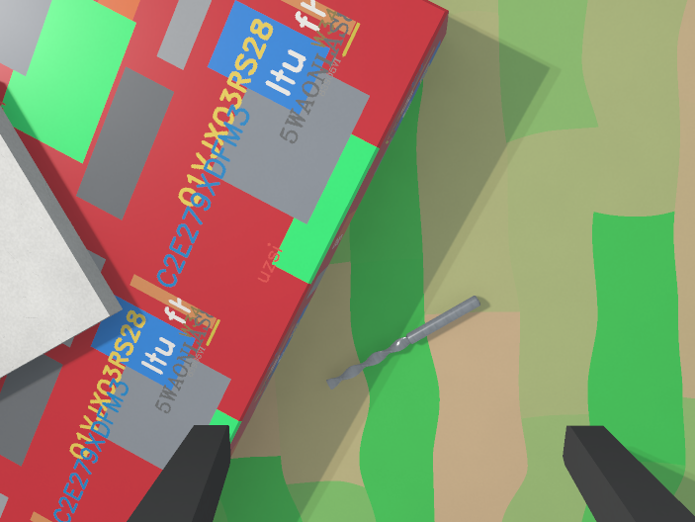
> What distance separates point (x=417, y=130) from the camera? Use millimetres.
~180 millimetres
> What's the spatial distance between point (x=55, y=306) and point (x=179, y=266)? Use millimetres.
~38 millimetres
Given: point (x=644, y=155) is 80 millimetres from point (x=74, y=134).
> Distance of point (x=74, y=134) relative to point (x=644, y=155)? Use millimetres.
80 millimetres
